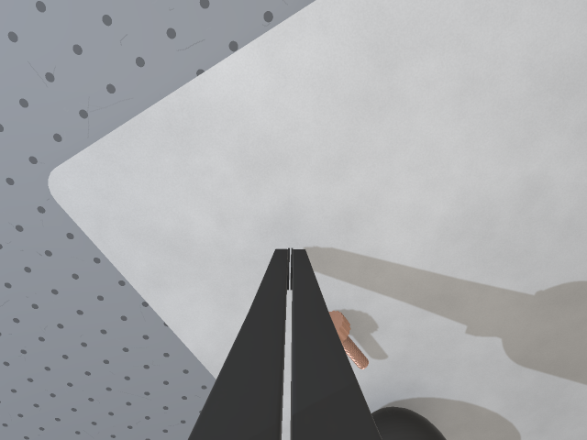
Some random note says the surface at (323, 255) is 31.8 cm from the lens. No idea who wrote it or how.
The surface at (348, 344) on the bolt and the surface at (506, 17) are 17.5 cm apart.
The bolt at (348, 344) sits 16.7 cm from the camera.
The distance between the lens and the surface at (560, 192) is 14.6 cm.
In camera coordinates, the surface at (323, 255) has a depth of 15.9 cm.
